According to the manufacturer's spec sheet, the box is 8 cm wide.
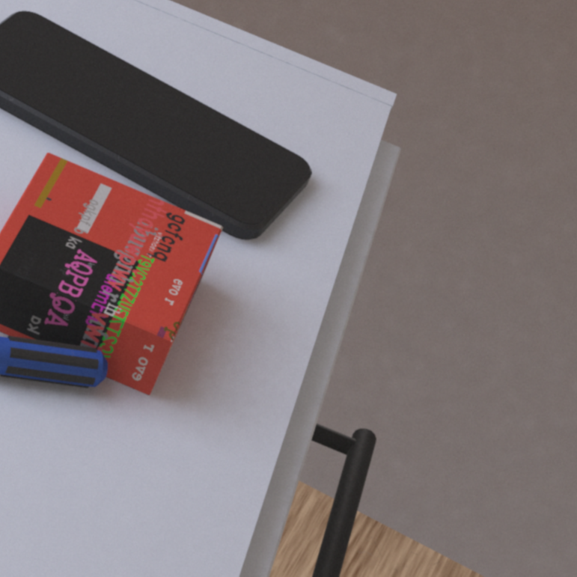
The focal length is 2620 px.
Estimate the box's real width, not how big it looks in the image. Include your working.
Actual size: about 8.0 cm (from the question)
So the width is 8.0 cm.
